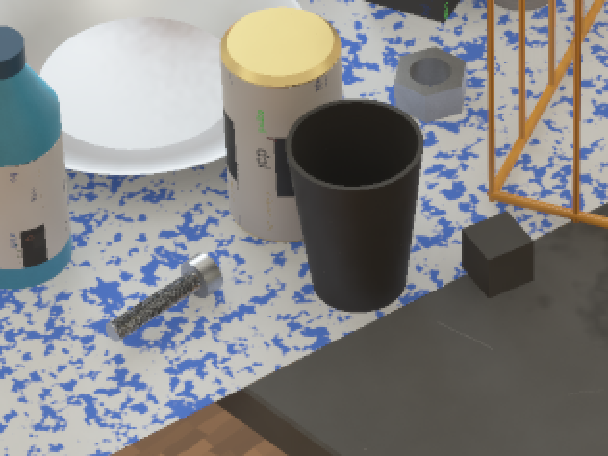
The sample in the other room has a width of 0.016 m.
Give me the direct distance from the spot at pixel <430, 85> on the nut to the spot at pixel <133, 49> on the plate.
Around 0.18 m.
